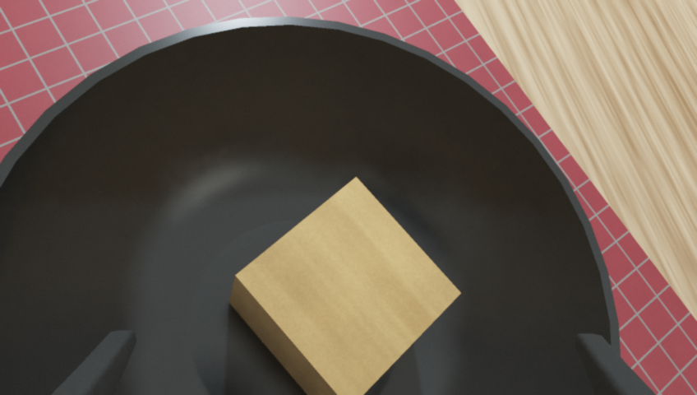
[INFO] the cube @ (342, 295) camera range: 6 inches
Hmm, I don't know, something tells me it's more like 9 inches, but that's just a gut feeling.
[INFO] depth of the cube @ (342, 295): 6 inches
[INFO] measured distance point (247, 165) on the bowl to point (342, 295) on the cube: 3 inches
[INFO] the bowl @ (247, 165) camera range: 8 inches
